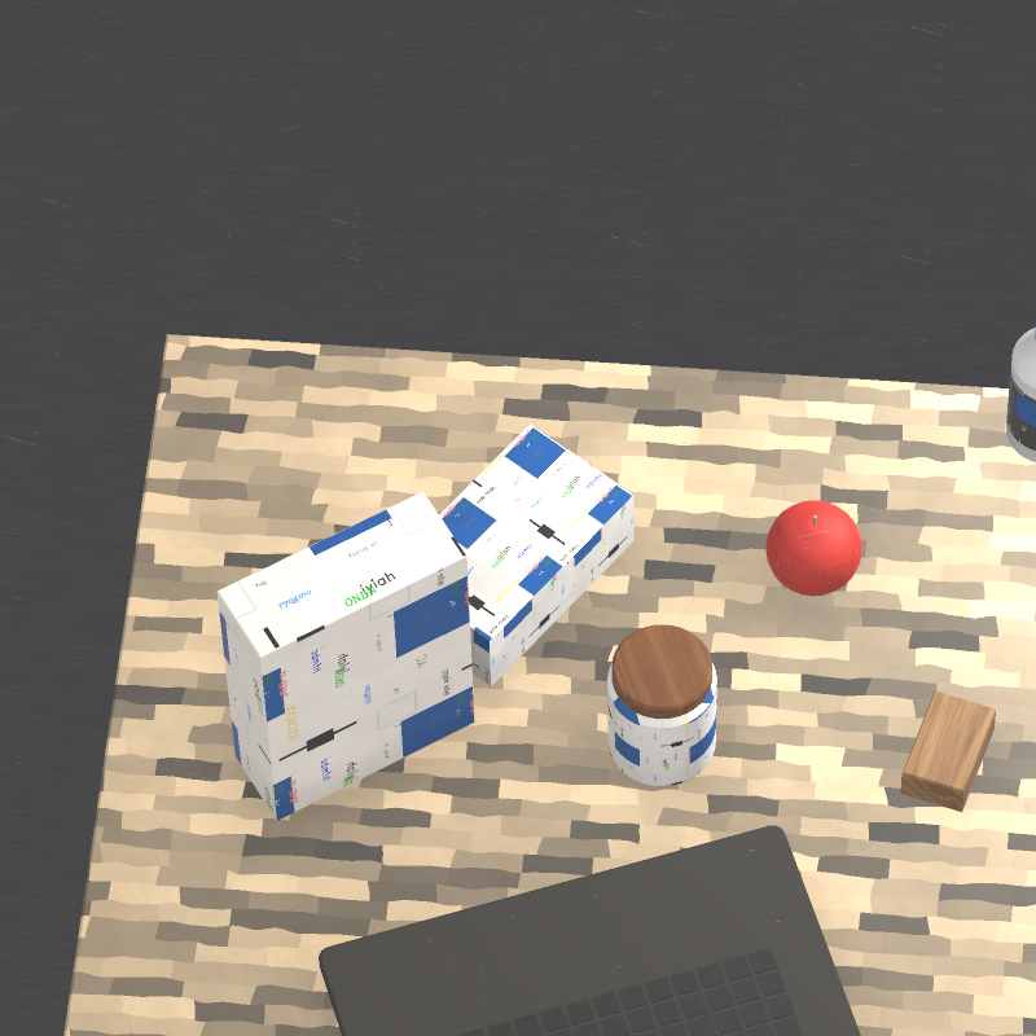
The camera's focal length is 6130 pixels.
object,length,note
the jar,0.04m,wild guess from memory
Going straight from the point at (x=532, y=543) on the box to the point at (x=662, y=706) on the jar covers 0.19m.
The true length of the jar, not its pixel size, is 0.12m.
